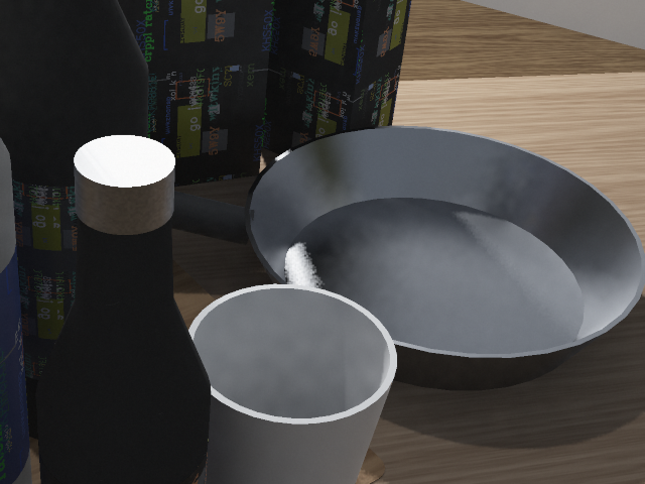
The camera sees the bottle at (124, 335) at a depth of 35.3 centimeters.
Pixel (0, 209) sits 40.2 centimeters from the camera.
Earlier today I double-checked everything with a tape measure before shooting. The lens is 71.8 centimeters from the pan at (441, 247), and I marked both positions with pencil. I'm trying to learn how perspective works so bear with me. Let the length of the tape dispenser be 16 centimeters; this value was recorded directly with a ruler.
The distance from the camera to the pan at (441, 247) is 71.8 centimeters.
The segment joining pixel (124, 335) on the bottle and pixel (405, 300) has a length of 33.5 centimeters.
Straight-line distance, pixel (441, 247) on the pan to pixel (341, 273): 7.6 centimeters.
